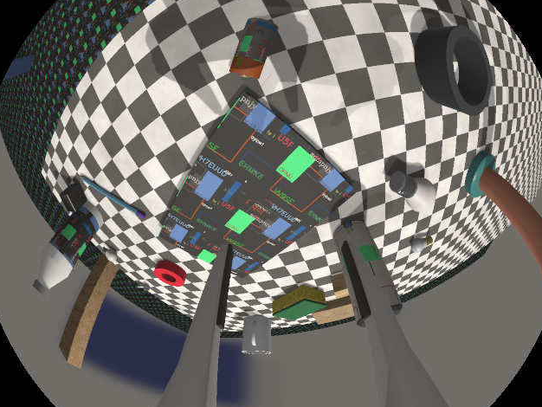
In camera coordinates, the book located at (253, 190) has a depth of 189 mm.
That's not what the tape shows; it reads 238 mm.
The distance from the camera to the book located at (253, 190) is 238 mm.
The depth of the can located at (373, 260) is 221 mm.
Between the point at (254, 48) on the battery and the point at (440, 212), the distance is 458 mm.
